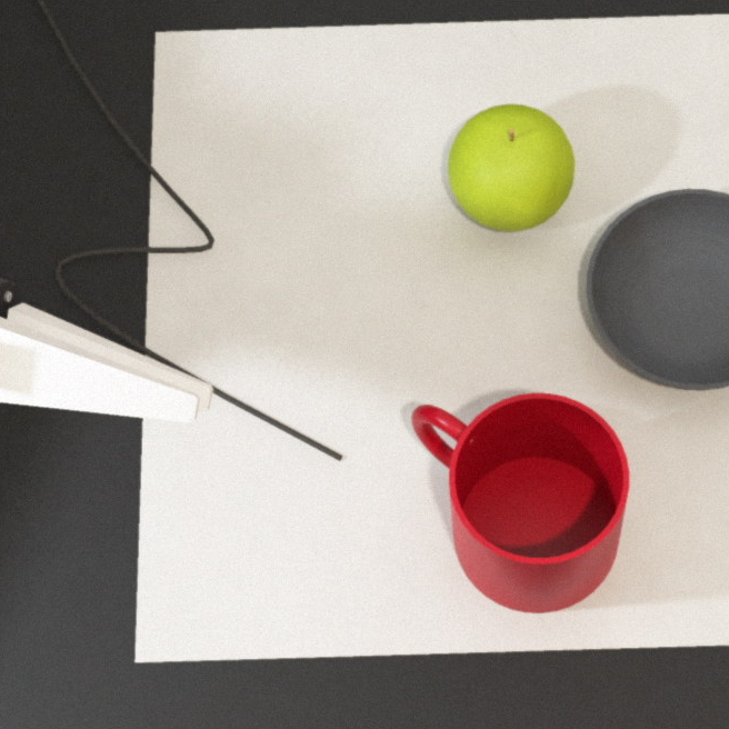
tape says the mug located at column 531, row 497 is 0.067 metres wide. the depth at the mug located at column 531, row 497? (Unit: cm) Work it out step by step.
Real span = 6.7 cm, as given
Edges: (453, 520), (627, 460)
Span in pixels = √((627 − 453)² + (520 − 460)²) = 184 px
Focal length ≈ 2000 px
Distance from the camera = focal length × real span ÷ span in pixels = 2000 × 6.7 ÷ 184 = 72.8 cm
